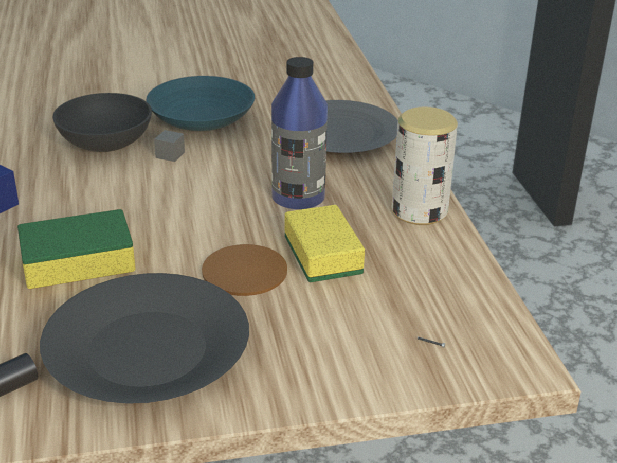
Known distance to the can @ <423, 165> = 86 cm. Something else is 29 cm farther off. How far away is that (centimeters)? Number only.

115

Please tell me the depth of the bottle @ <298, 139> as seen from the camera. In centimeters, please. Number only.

87.7

